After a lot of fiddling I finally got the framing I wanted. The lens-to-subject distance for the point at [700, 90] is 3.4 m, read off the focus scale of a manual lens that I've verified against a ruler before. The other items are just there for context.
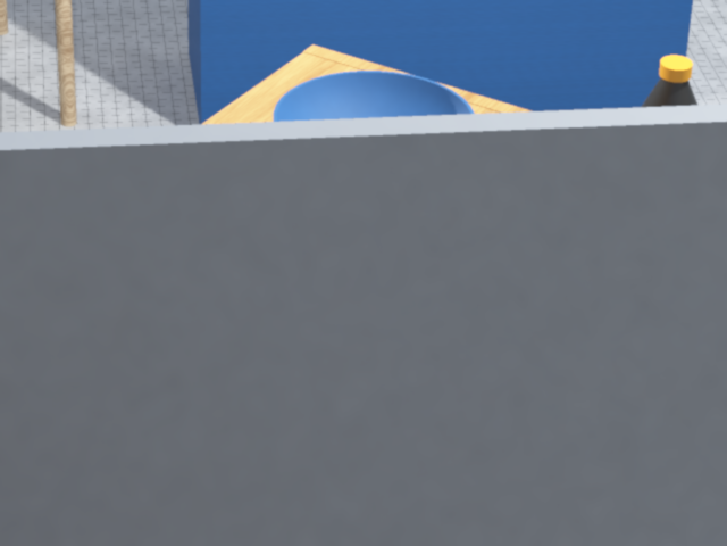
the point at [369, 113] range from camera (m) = 1.58
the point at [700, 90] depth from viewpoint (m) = 3.4
